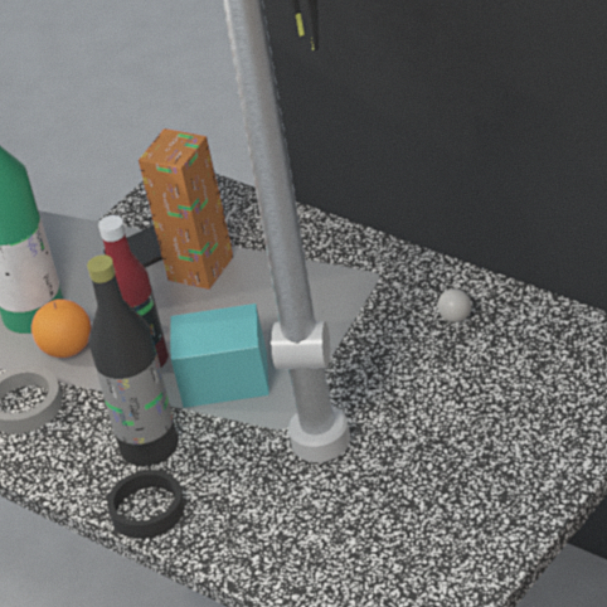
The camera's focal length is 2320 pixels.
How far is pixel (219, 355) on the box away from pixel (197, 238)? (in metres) 0.23
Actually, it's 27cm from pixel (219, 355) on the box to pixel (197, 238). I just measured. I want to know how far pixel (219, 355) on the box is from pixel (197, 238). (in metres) 0.27
